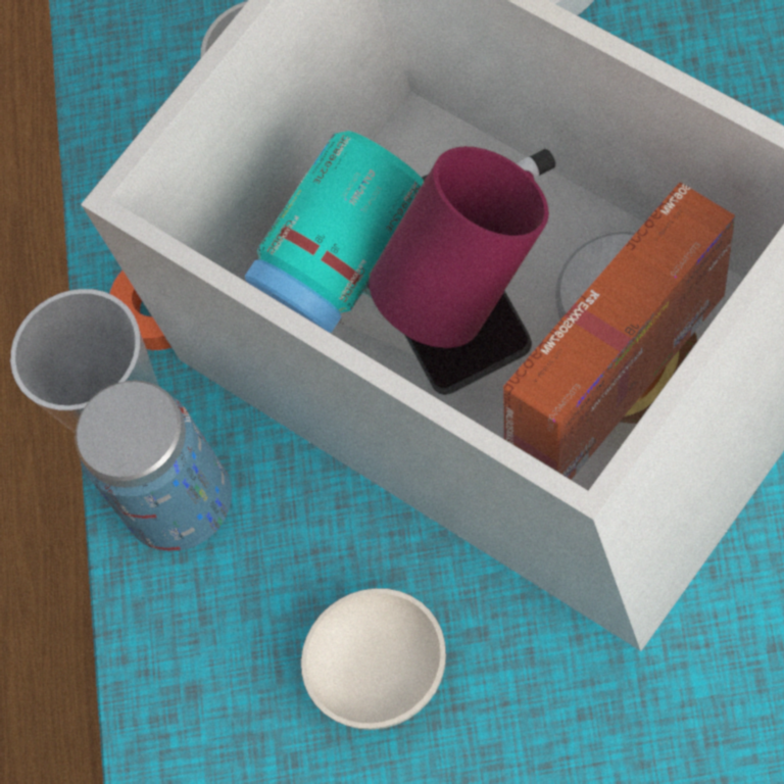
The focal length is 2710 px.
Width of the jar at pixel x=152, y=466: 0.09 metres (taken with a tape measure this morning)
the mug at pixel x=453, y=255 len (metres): 0.15
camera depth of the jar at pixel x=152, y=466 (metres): 2.09
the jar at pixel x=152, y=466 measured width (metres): 0.09
